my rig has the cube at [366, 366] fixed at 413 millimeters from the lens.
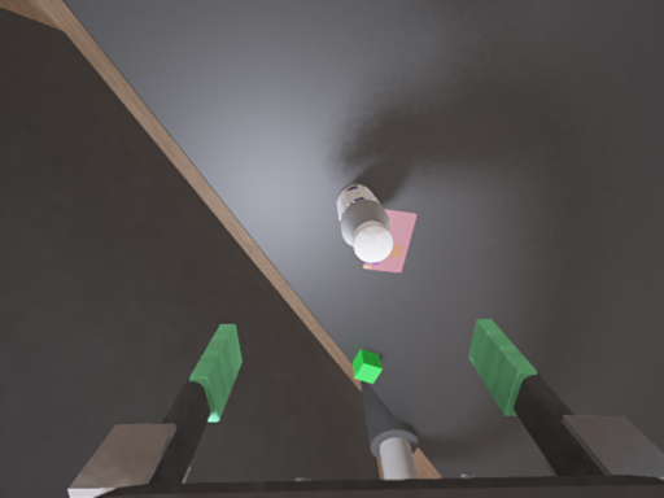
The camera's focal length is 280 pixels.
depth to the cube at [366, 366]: 413 millimeters.
